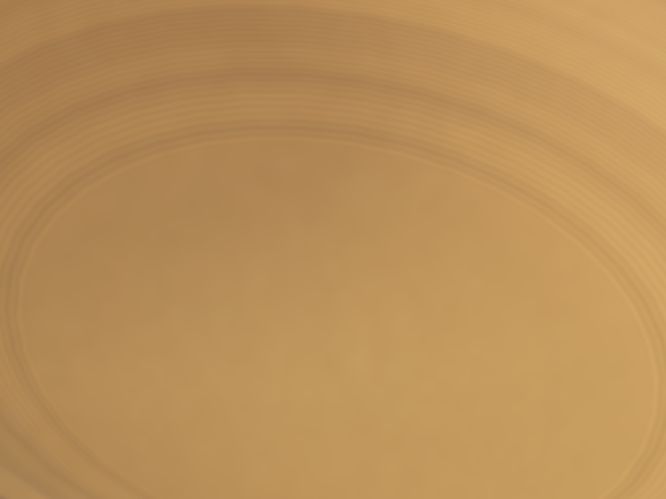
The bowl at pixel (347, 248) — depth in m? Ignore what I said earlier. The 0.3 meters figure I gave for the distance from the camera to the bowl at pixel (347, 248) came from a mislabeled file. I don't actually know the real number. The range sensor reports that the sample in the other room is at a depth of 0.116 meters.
0.388 meters

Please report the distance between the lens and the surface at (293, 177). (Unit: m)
0.4 meters

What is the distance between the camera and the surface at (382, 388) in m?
0.364 meters

